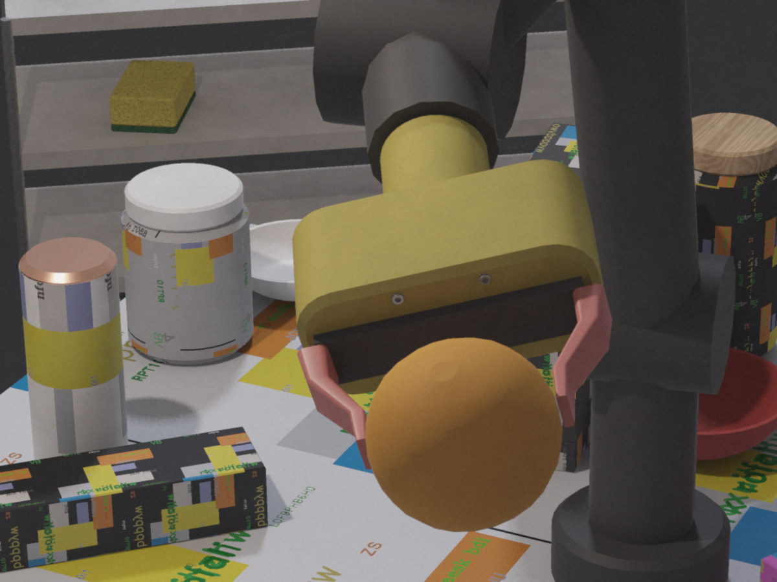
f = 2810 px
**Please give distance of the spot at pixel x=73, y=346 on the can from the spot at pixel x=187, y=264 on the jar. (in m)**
0.16 meters

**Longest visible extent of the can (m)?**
0.12 meters

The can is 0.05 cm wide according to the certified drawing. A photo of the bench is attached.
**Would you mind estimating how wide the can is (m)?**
Roughly 0.05 meters. The 0.05 cm figure must have the wrong number or unit.

